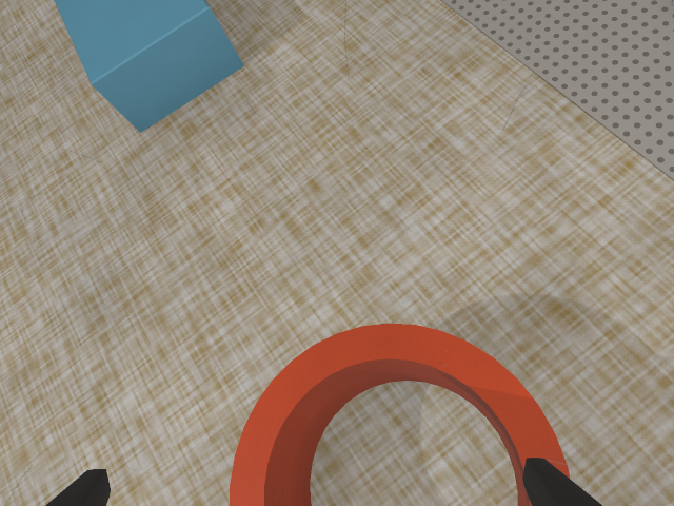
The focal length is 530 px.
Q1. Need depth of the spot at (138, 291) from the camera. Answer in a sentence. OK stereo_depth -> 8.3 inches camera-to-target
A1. No need to estimate: it's 8.3 inches.

